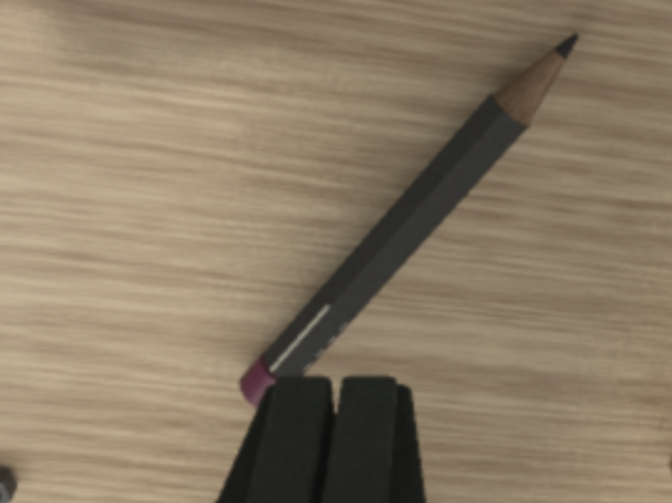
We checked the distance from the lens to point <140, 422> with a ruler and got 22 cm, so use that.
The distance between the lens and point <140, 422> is 22 cm.
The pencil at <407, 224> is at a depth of 18 cm.
